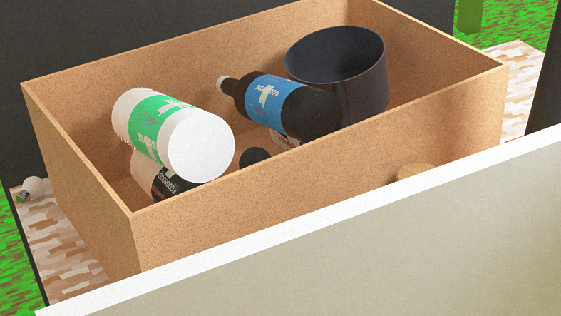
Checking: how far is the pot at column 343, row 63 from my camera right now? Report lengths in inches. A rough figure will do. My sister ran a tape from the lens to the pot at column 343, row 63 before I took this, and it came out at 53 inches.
53 inches
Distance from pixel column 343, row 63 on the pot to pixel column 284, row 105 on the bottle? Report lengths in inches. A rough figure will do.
about 14 inches
